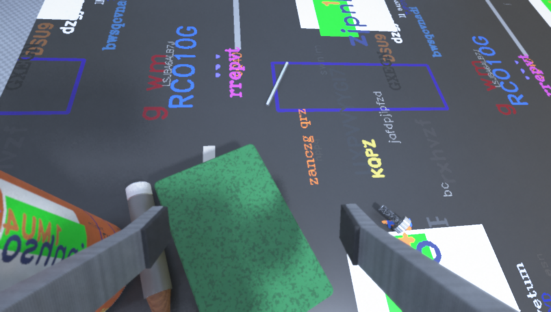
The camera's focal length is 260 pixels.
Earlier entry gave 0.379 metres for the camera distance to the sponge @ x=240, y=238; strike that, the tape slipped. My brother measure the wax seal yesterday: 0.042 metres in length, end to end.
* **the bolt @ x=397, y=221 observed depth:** 0.206 metres
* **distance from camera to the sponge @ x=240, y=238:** 0.164 metres
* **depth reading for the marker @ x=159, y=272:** 0.166 metres
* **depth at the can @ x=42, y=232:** 0.098 metres
